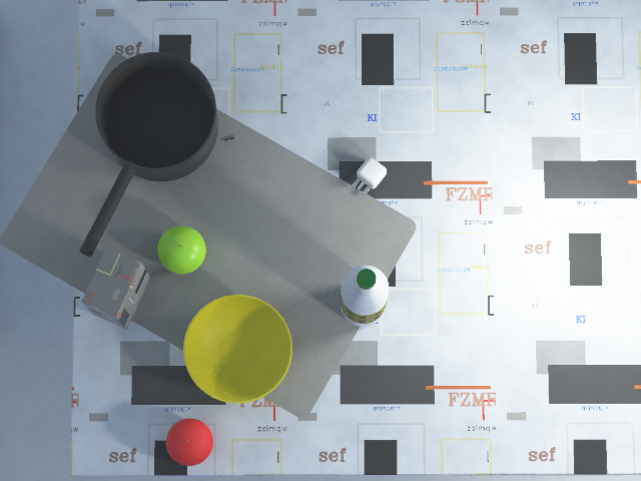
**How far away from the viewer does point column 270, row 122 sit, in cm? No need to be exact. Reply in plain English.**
I'd estimate 339 cm.

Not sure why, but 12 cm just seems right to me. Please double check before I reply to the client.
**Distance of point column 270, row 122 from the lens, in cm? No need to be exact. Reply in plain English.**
Close to 339 cm.

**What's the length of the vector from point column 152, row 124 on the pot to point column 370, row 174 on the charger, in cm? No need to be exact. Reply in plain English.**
Roughly 38 cm.

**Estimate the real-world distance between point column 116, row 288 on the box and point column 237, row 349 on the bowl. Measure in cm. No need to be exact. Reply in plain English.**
Estimated: 26 cm.

